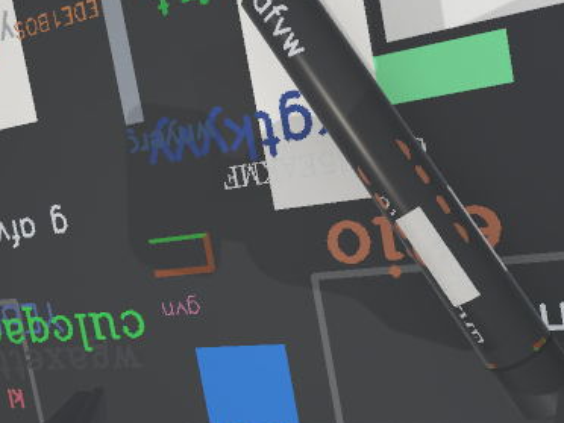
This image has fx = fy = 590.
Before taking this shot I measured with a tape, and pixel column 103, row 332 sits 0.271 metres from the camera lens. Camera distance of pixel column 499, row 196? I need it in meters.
About 0.202 metres.
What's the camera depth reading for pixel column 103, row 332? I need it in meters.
0.271 metres.
